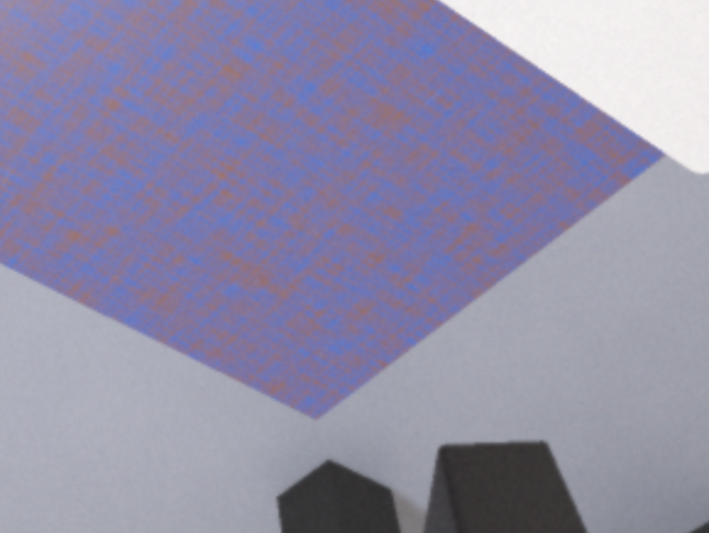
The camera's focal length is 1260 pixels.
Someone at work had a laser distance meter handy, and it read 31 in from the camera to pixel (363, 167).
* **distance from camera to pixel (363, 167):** 31 in.
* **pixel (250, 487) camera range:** 121 in.
